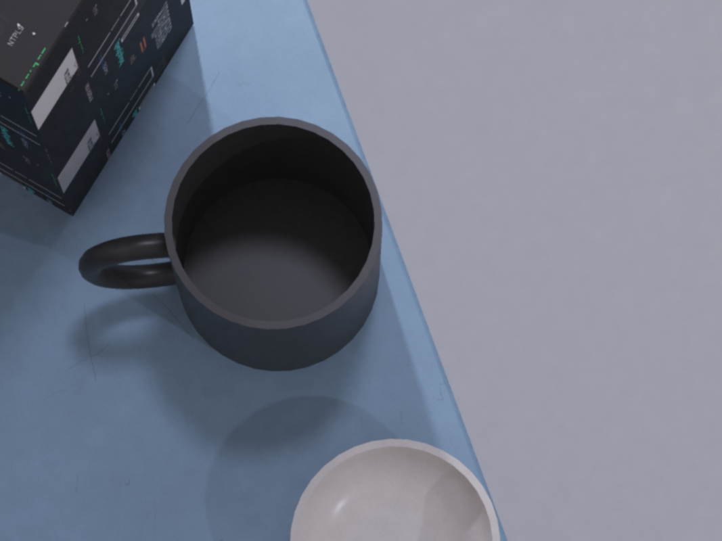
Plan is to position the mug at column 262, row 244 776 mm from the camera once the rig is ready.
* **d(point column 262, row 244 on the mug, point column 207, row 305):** 99 mm
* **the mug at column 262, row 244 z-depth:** 1196 mm
